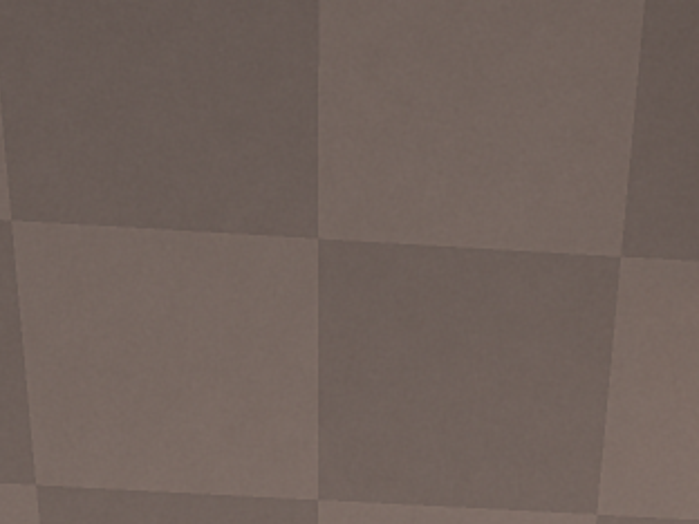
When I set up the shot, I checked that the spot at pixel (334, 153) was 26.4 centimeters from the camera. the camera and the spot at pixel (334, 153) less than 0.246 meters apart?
no
